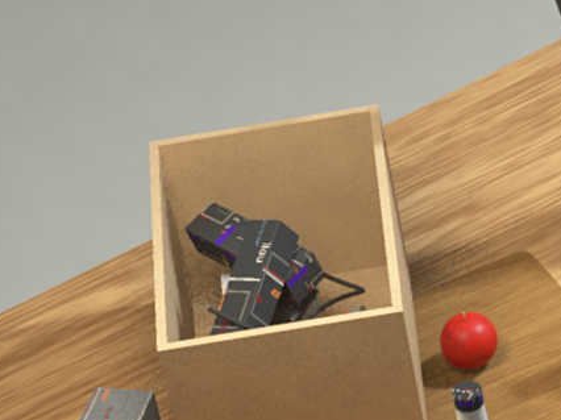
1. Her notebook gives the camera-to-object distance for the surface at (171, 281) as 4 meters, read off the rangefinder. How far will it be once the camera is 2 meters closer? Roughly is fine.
Going by the figure you gave, it's 2 meters.
